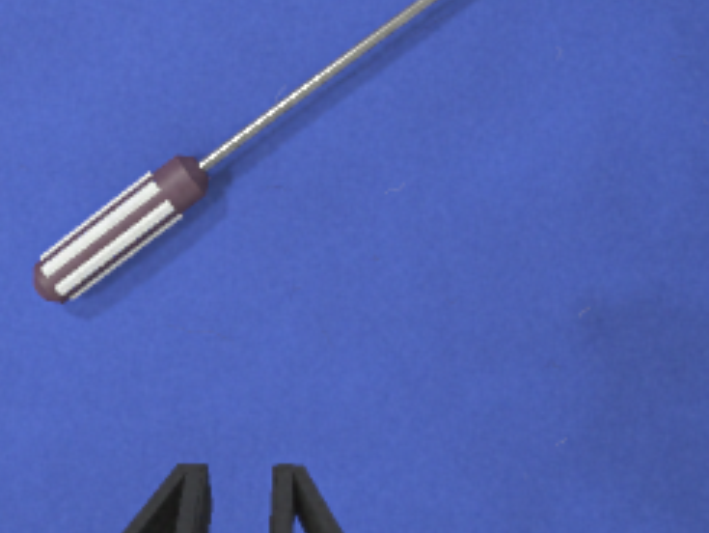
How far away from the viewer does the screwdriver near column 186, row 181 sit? 0.196 meters
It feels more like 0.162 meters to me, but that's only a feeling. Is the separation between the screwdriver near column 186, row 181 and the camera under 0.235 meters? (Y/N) Y
